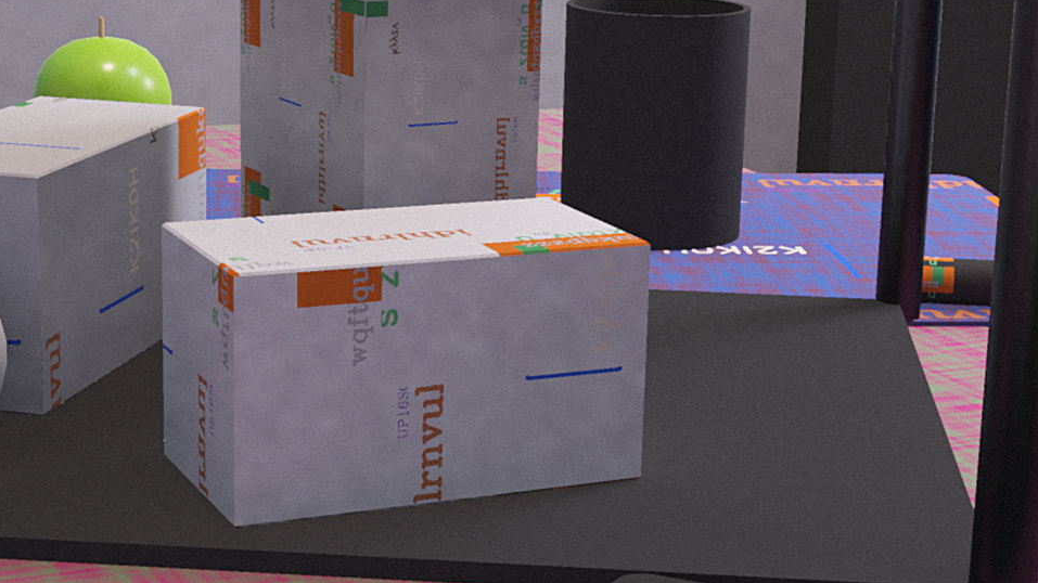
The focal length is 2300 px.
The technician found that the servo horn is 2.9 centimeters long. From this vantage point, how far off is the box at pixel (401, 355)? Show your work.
Physical size ~ 13.8 cm
Opposite edges: (164, 377), (646, 345)
Size in pixels = sqrt((646 - 164)**2 + (377 - 345)**2) = 483 px
Depth = focal length * physical size / size in pixels = 2300 * 13.8 / 483 = 65.7 cm
